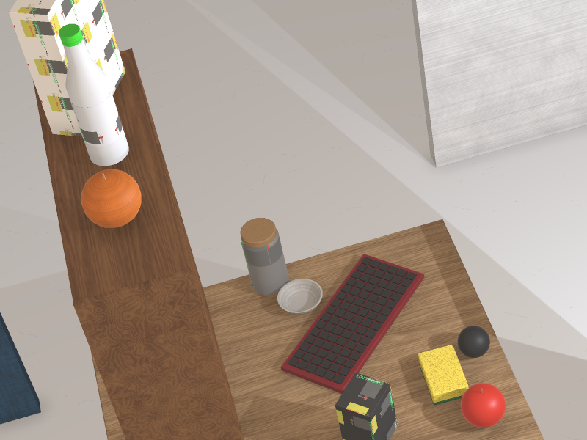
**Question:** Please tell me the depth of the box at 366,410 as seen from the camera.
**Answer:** 2.45 meters.

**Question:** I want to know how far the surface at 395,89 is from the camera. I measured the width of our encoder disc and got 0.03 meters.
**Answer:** 4.17 meters.

